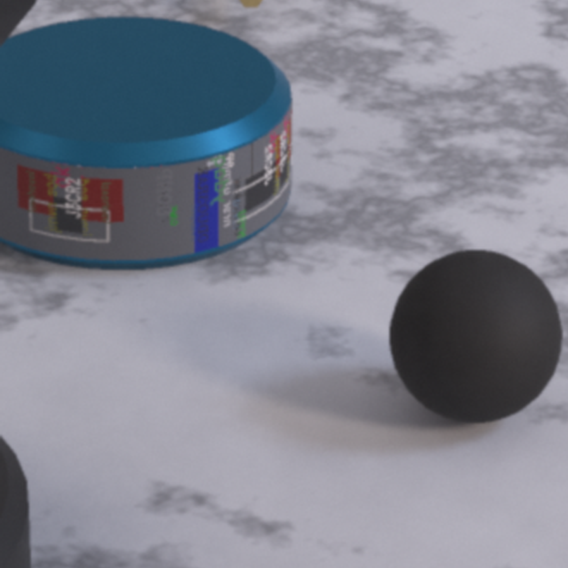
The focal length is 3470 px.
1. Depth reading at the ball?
77.5 cm
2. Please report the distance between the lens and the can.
84.3 cm
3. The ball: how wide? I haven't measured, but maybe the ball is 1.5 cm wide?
3.9 cm
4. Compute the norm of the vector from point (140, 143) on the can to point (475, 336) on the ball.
11.7 cm
